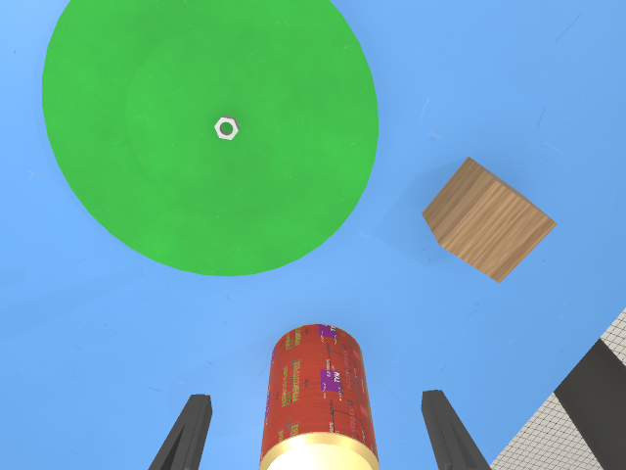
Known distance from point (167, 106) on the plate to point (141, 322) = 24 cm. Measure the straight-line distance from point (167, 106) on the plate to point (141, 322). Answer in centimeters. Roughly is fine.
24 cm.

